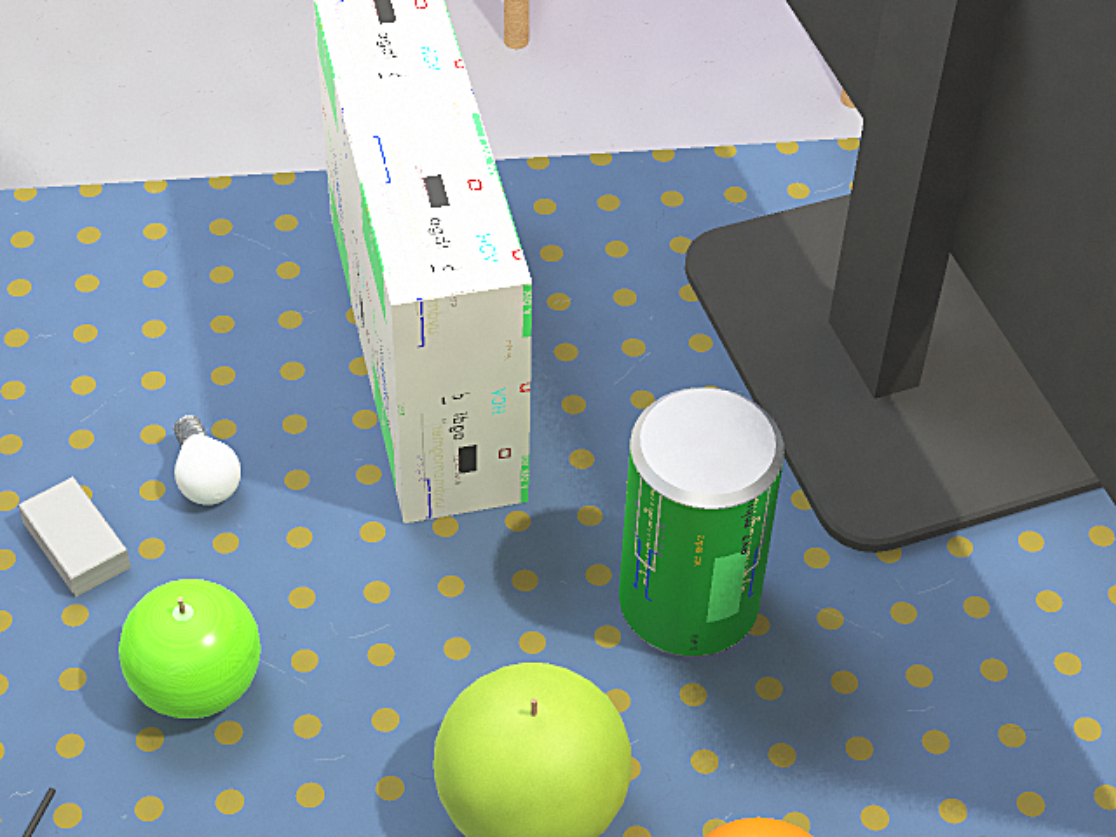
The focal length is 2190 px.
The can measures 6.5 centimetres across.
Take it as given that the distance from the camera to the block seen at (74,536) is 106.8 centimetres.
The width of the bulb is 3.6 centimetres.
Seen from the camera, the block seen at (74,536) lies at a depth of 106.8 centimetres.
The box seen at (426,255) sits 98.8 centimetres from the camera.
